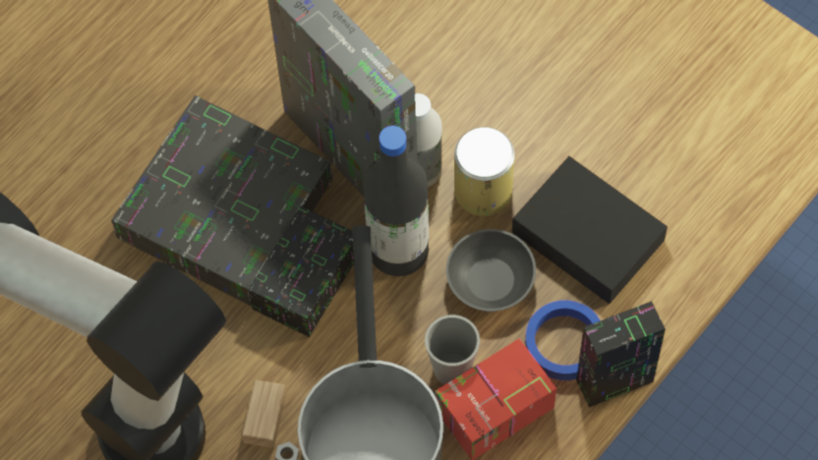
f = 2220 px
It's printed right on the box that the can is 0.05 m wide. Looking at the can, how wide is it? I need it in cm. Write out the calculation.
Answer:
Real span = 5.0 cm (from the question)
There's nothing to calculate: the width is 5.0 cm.
